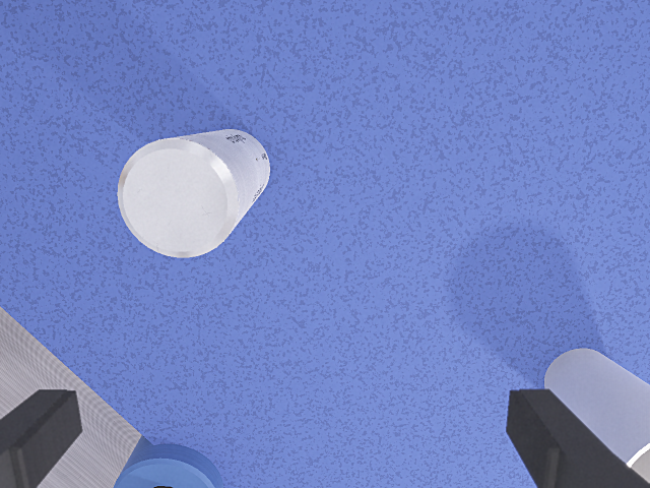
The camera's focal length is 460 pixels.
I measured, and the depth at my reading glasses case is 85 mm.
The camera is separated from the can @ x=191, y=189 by 197 mm.
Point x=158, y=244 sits 204 mm from the camera.
